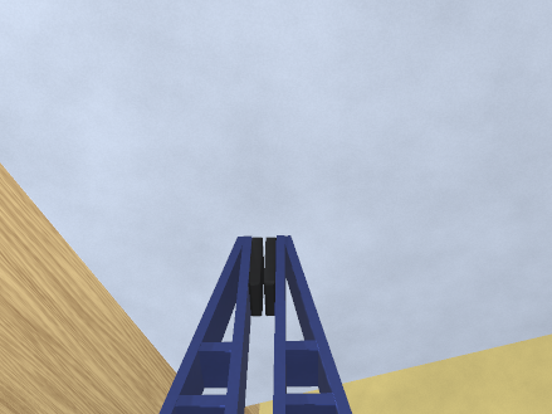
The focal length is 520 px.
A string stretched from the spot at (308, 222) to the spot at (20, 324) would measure 137.7 centimetres.
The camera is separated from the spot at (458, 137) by 22.1 centimetres.
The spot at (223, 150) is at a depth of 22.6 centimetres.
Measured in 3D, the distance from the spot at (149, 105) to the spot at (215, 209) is 6 centimetres.
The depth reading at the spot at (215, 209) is 24.6 centimetres.
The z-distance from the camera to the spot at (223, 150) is 22.6 centimetres.
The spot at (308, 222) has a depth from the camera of 25.1 centimetres.
